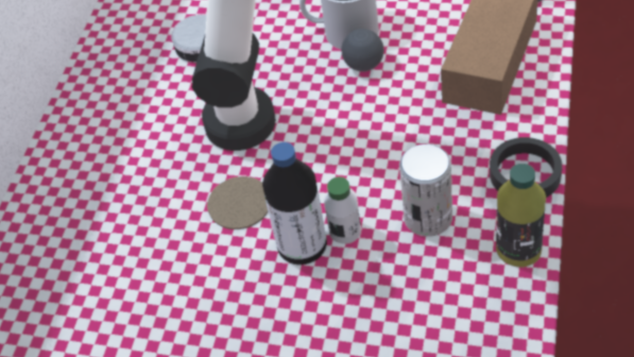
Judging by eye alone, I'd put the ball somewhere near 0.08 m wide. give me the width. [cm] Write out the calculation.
Distance from the camera: about 163.6 cm
Endpoints: (347, 65), (377, 35)
Span in pixels = sqrt((377 - 347)^2 + (65 - 35)^2) = 42 px
Focal length: about 1070 px
Actual span = distance from the camera * span in pixels / focal length = 163.6 * 42 / 1070 = 6.4 cm
